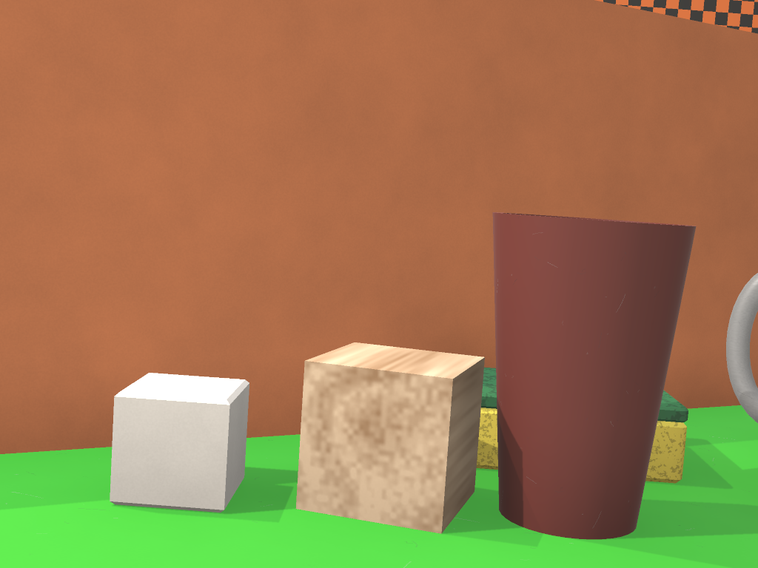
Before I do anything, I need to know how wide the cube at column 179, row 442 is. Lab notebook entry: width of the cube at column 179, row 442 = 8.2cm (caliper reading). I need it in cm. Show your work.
True size = 8.2 cm (from the question)
So the width is 8.2 cm.
